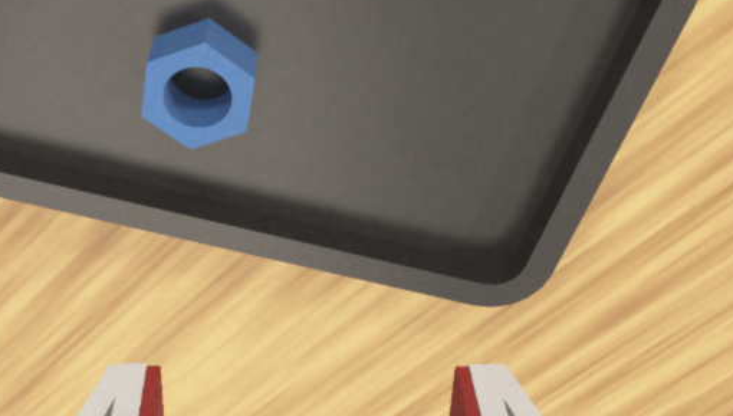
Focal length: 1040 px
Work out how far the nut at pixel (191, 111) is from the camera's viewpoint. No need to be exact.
26 centimetres
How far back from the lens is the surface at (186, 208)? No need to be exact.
27 centimetres
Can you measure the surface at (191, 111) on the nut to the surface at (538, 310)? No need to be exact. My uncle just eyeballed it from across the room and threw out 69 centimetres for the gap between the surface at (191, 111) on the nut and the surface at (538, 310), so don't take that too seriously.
12 centimetres
